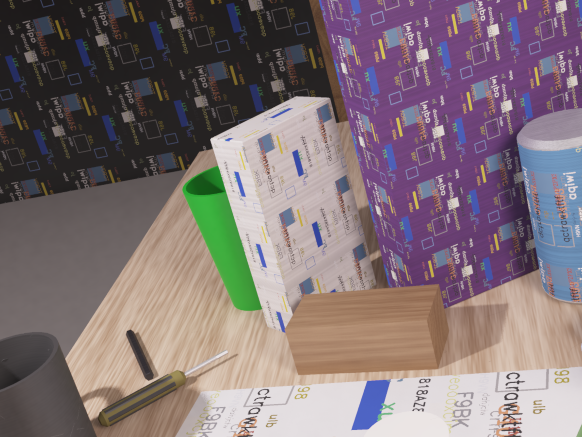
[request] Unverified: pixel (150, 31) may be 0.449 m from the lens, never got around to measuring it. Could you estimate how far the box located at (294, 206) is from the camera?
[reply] I'd estimate 0.671 m.
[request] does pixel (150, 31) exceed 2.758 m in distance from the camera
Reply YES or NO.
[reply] YES
